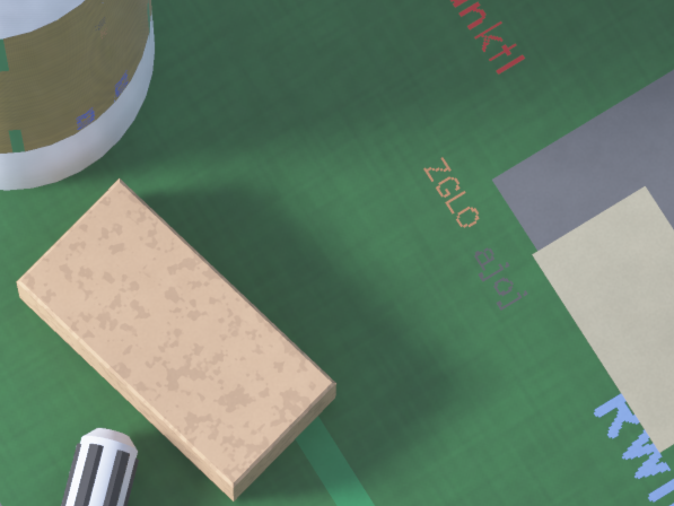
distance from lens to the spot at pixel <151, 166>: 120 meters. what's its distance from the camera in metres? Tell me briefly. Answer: About 1.4 meters, going by the photo. Is 120 meters a typo?
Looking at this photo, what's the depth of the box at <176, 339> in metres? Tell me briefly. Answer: Its depth is about 1.37 meters.
